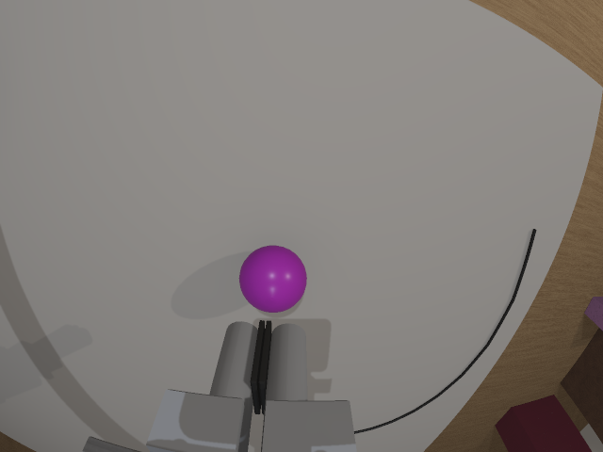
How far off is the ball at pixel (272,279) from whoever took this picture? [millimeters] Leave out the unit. 171
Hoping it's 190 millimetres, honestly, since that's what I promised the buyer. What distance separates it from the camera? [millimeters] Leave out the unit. 171
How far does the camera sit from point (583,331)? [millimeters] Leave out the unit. 1258
